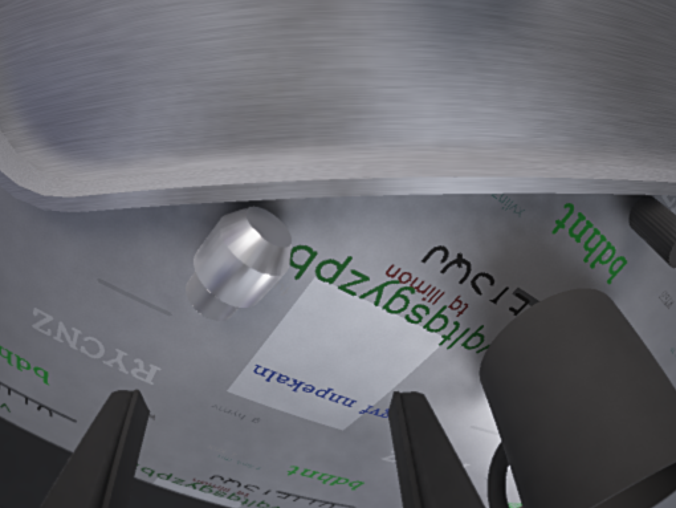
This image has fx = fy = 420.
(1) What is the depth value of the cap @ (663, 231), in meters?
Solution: Roughly 0.117 m.
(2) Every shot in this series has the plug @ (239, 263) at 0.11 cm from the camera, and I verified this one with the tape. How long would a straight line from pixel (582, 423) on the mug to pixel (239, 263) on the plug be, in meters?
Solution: ~0.117 m
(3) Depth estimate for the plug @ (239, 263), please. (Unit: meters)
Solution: 0.11 cm can't be right. It looks like about 0.106 m.
